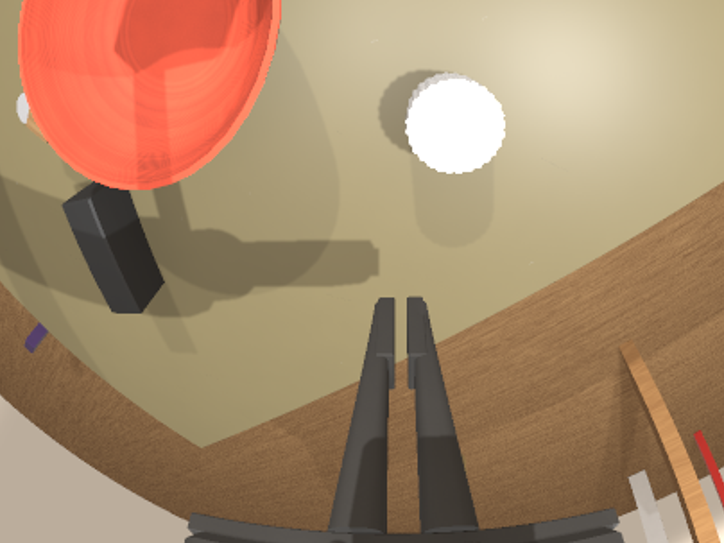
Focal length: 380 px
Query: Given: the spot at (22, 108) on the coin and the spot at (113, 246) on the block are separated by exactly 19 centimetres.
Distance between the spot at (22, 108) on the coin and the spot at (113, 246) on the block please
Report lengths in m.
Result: 0.19
